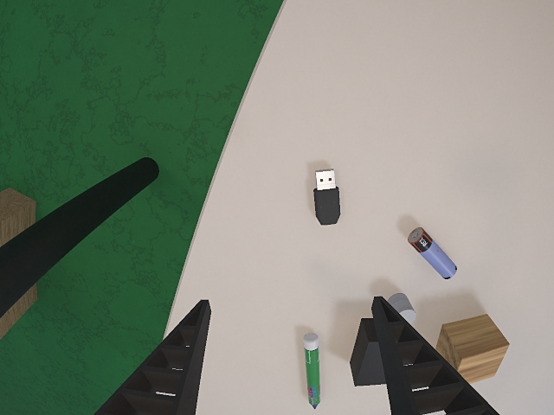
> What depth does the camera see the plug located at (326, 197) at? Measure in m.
0.199 m.
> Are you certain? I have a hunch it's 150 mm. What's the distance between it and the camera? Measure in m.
0.199 m.
